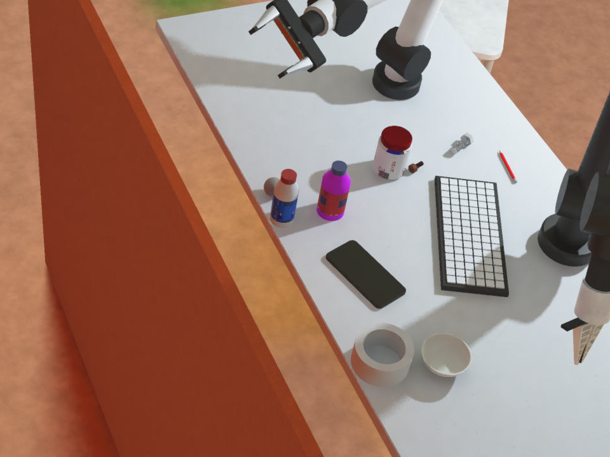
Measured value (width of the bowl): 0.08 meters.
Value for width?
0.08 meters
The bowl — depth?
1.85 meters
